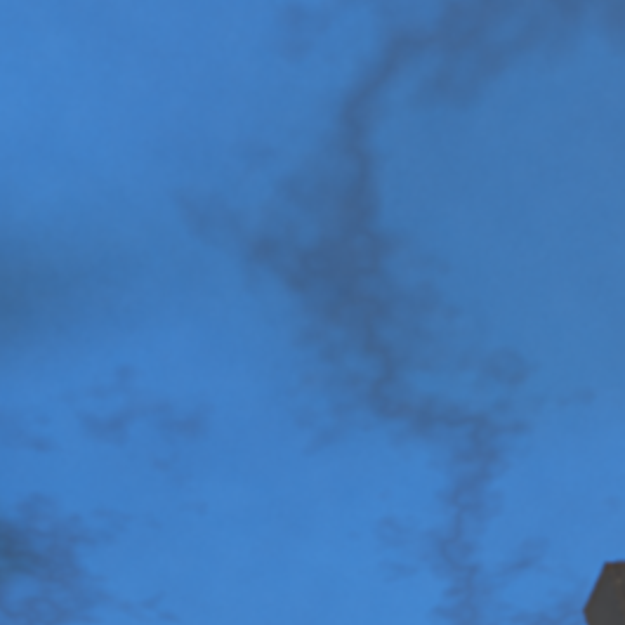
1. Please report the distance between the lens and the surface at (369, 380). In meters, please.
I'd estimate 0.143 metres.
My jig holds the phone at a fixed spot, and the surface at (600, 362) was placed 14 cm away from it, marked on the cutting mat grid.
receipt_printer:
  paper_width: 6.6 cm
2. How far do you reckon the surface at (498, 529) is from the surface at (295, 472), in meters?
It comes to 0.046 metres.
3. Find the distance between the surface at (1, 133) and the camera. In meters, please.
That's 0.114 metres.
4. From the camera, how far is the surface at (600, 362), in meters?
It's 0.14 metres, as stated.
